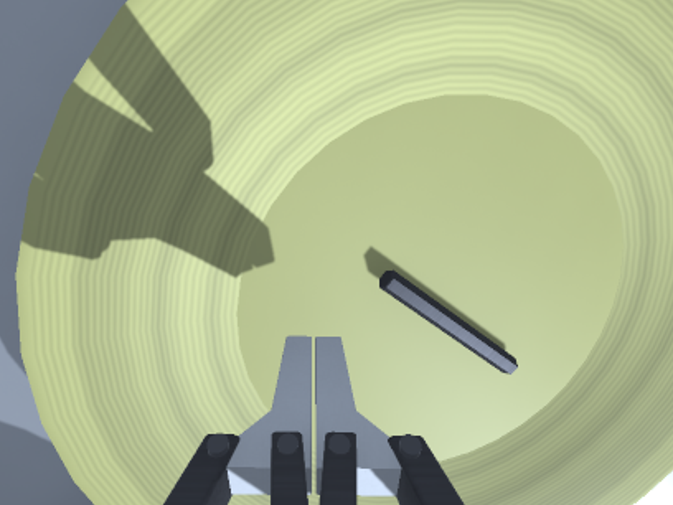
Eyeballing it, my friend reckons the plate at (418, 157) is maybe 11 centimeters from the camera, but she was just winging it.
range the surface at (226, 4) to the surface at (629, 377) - 21 centimeters
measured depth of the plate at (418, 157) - 12 centimeters
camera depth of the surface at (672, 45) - 12 centimeters
